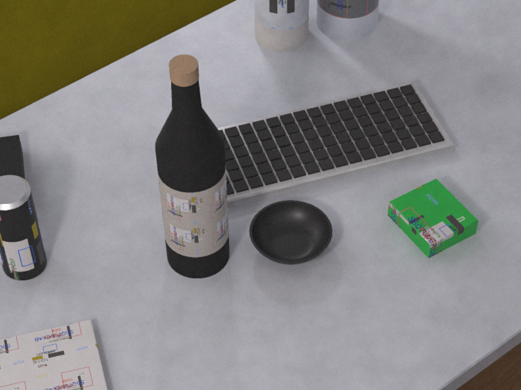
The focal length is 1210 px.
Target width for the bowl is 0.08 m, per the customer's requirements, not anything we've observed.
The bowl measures 0.1 m across.
